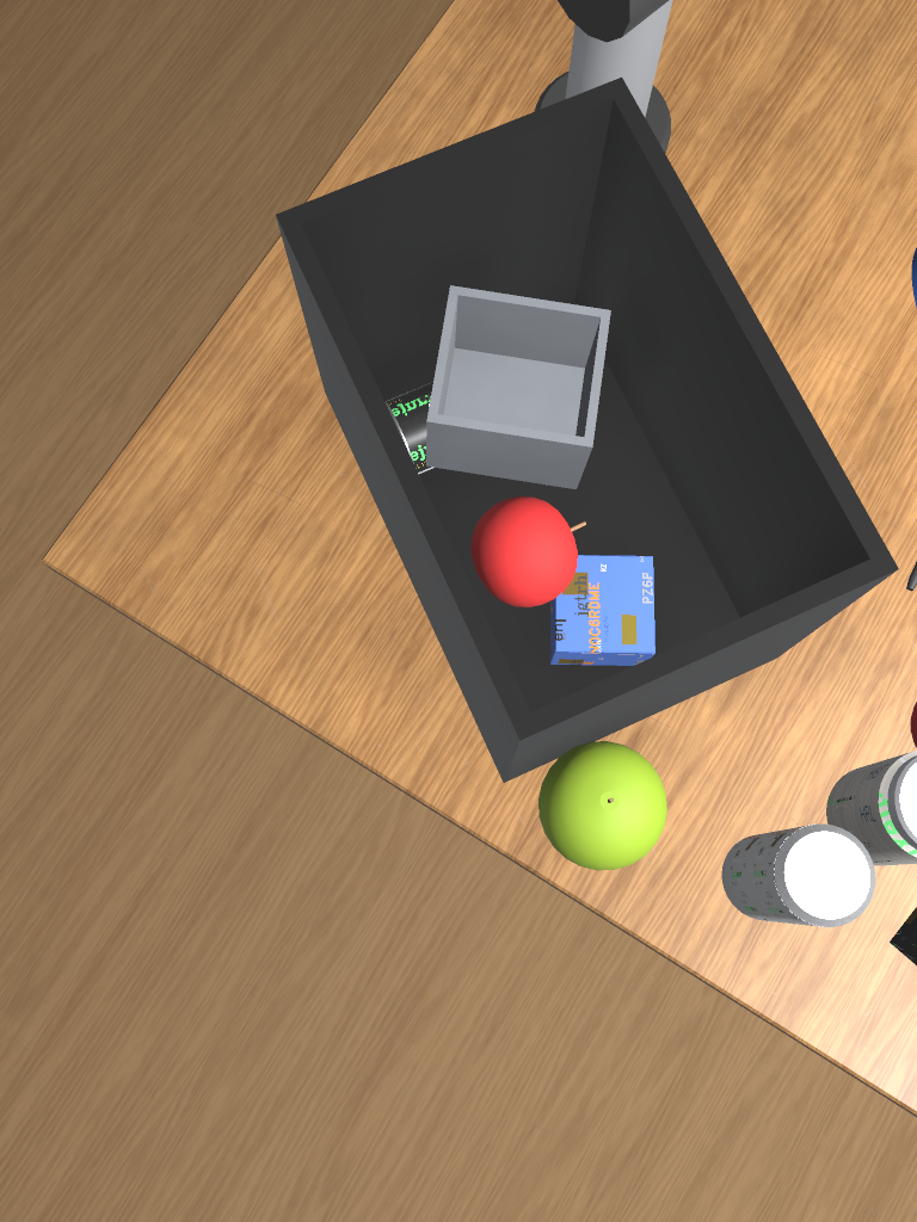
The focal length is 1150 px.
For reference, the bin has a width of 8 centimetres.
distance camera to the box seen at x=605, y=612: 59 centimetres
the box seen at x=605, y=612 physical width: 5 centimetres
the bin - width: 8 centimetres
